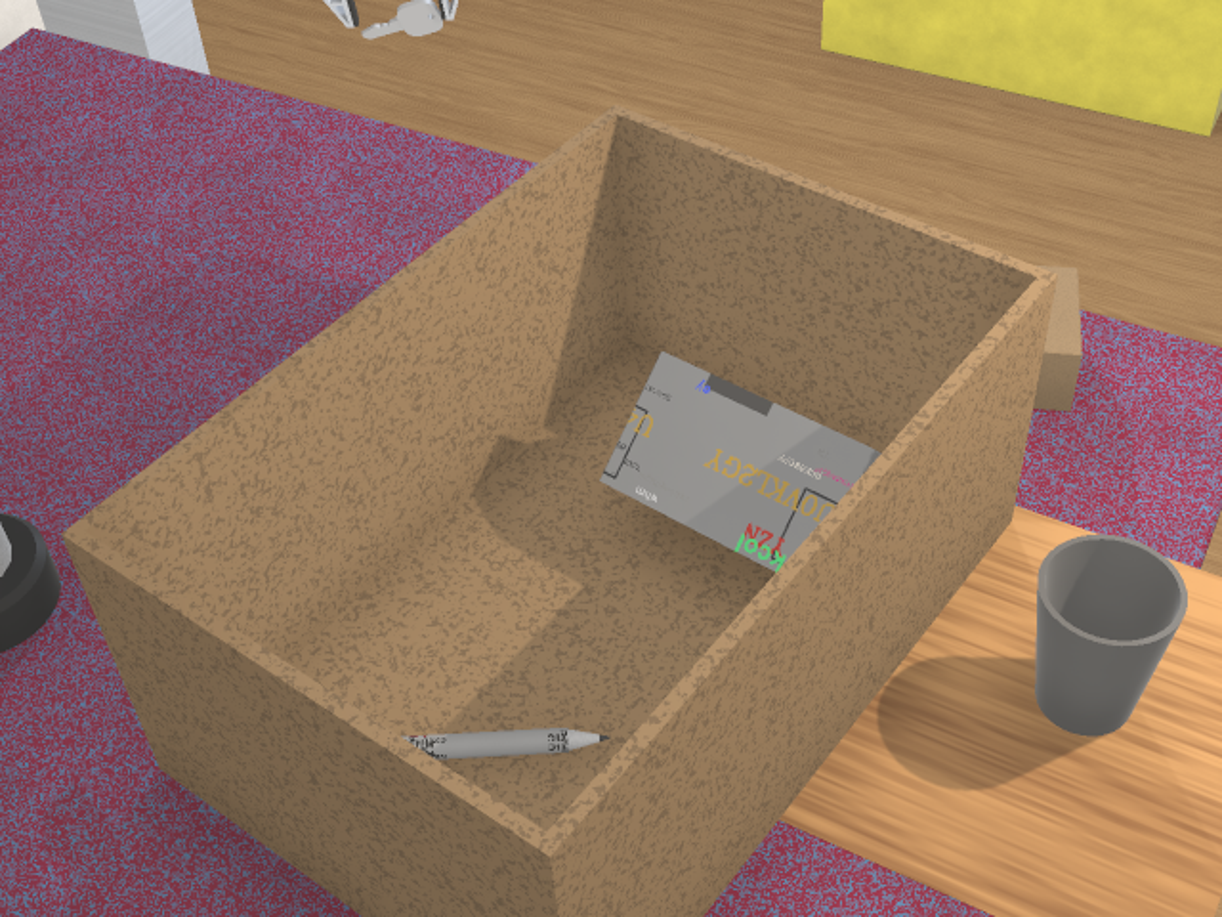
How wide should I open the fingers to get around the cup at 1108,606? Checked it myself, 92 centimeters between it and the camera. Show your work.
Distance: about 92.0 cm (from the question)
Edge pixels: (1038, 633), (1171, 636)
Span in the image = sqrt((1171 - 1038)^2 + (636 - 633)^2) = 133 px
Focal length: about 1640 px
Physical span = distance * span in the image / focal length = 92.0 * 133 / 1640 = 7.5 cm
